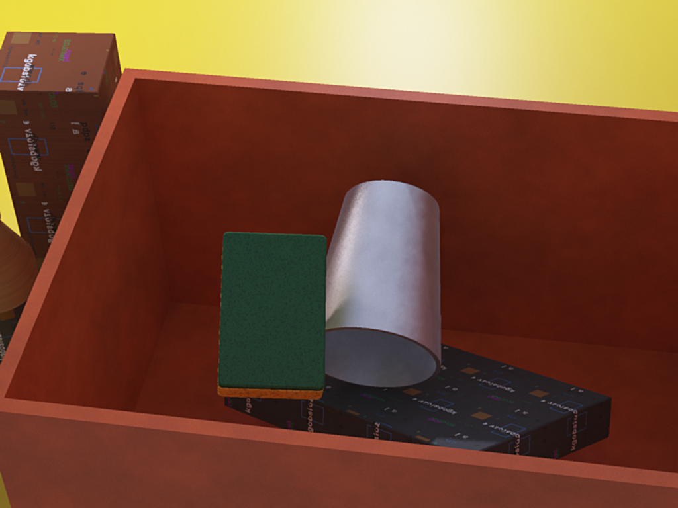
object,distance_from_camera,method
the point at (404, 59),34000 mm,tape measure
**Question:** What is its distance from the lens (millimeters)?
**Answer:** That 34000 mm doesn't fit this picture. I'd estimate 1482 mm.

